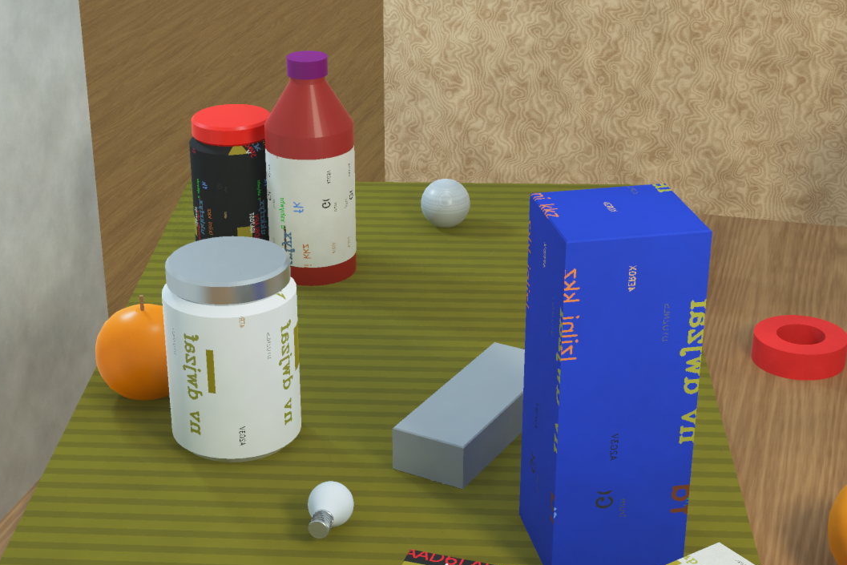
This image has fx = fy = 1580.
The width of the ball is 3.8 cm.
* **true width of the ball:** 3.8 cm
